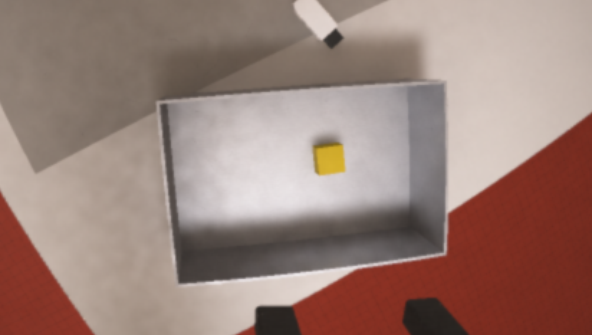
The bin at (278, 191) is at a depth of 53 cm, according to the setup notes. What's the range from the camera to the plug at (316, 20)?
~49.8 cm
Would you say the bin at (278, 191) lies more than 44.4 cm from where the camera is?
yes
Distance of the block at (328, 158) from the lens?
~51.2 cm
